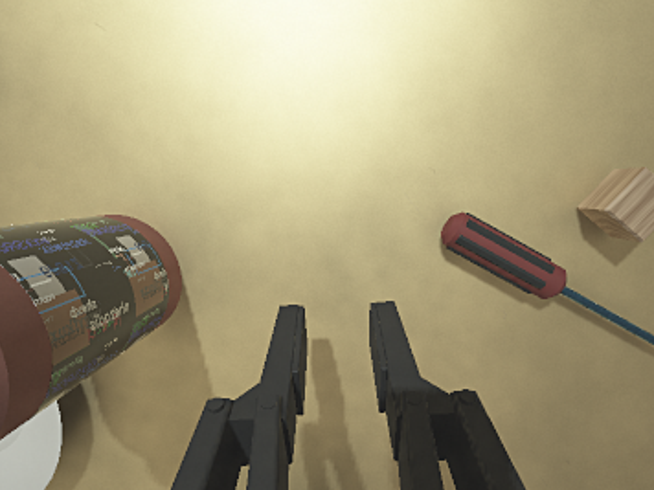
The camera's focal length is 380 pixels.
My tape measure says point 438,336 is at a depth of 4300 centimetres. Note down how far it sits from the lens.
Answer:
That 4300 centimetres doesn't fit this picture. I'd estimate 19.5 centimetres.
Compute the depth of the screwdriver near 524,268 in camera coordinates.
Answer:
About 17 centimetres
